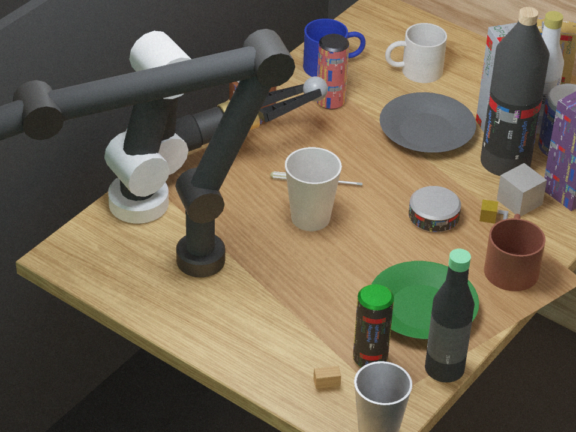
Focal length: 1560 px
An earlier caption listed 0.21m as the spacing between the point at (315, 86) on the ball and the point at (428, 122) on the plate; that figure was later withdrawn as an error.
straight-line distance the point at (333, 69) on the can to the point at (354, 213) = 0.29m
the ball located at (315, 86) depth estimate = 2.65m
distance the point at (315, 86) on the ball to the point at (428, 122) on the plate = 0.25m
